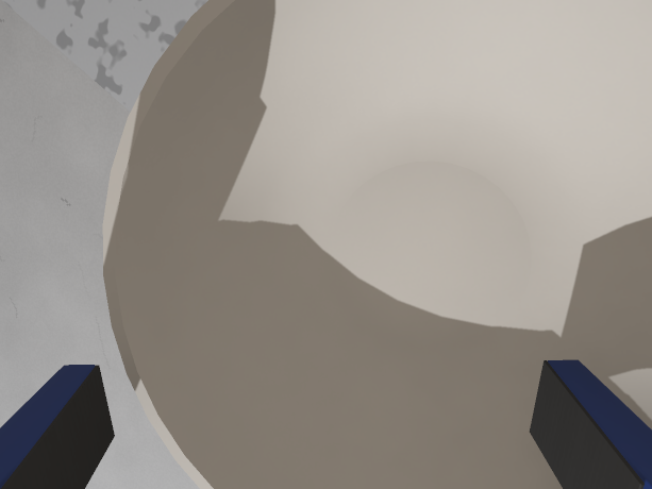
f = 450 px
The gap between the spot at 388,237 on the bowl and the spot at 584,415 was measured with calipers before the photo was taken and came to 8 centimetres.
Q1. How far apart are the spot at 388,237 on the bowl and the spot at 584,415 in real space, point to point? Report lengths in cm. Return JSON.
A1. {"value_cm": 8}

